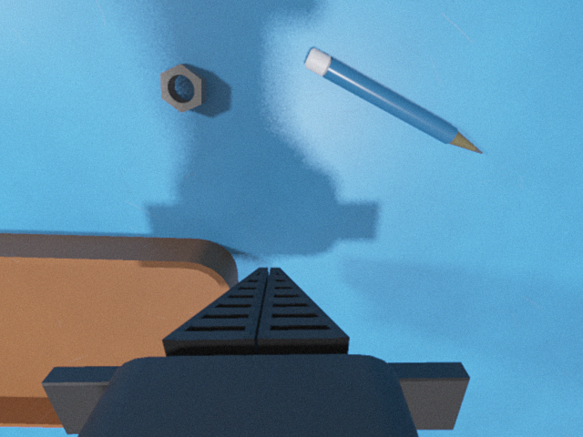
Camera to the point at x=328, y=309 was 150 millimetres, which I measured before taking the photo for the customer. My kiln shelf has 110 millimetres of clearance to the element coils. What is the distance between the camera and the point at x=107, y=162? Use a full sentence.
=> The range from the camera to the point at x=107, y=162 is 116 millimetres.
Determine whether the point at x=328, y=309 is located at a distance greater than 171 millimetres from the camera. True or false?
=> false
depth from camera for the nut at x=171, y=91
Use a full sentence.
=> Measured from the camera, the nut at x=171, y=91 is 101 millimetres away.
